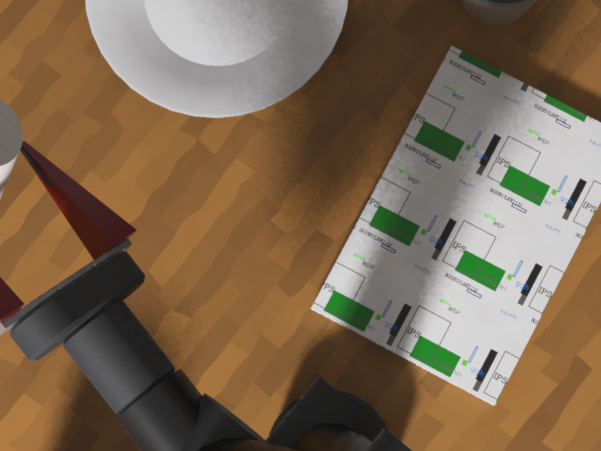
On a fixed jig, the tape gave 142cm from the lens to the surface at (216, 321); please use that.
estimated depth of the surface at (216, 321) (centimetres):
142
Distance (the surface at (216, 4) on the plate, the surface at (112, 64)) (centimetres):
10
